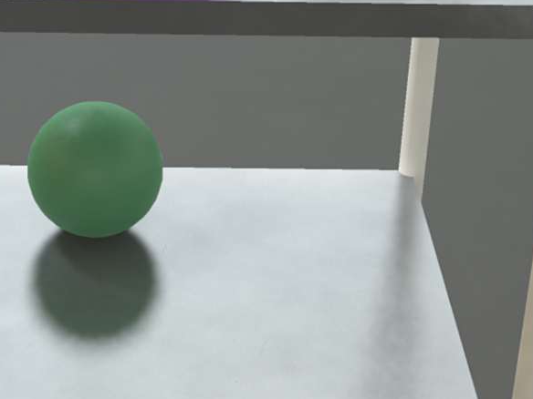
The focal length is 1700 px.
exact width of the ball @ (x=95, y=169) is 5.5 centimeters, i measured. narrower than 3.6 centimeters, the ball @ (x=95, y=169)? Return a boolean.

False

